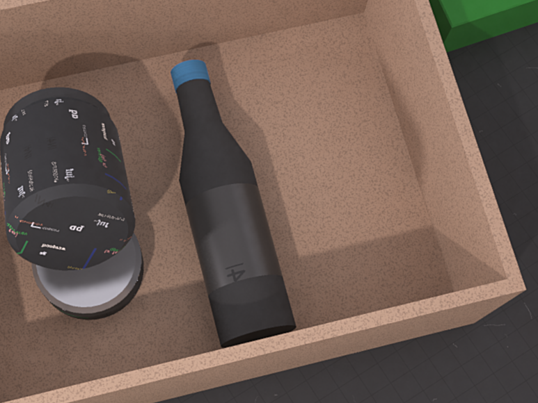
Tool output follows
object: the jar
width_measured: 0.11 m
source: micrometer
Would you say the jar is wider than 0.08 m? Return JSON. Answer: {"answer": true}
